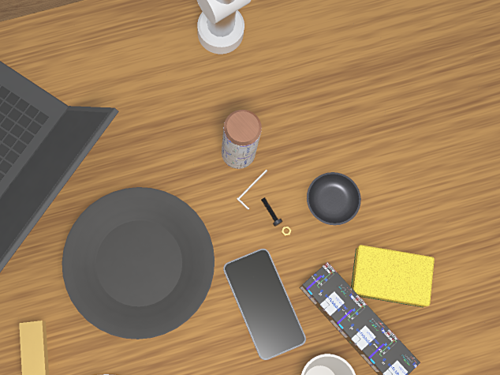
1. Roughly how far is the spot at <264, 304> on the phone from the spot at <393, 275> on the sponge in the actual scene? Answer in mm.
Roughly 193 millimeters in a straight line.
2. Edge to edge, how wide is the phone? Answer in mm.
Something like 73 millimeters.
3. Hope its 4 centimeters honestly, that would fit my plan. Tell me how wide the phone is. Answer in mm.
That'd be about 73 millimeters.
